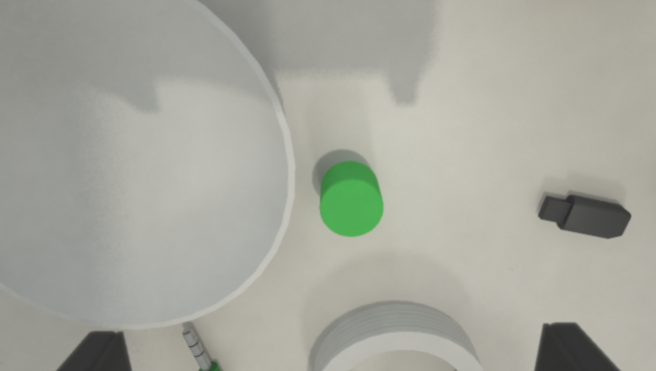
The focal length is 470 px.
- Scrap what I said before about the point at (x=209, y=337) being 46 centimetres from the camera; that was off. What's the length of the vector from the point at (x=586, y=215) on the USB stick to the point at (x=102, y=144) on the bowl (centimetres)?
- Just about 24.2 centimetres.
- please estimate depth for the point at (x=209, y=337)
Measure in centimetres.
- Depth: 27.4 centimetres.
